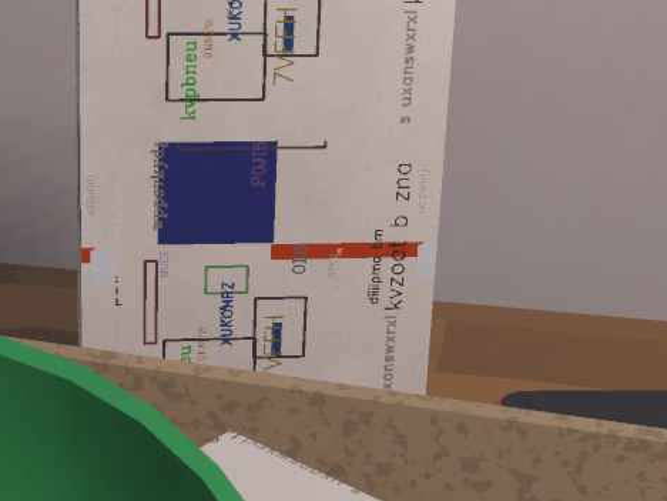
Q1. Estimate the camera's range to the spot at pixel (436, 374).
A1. 0.62 m.

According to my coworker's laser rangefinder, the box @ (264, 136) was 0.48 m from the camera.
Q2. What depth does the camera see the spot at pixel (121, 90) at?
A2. 0.47 m.

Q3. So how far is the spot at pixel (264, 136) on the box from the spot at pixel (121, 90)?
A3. 0.035 m.

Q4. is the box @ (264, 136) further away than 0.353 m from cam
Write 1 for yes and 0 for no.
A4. 1

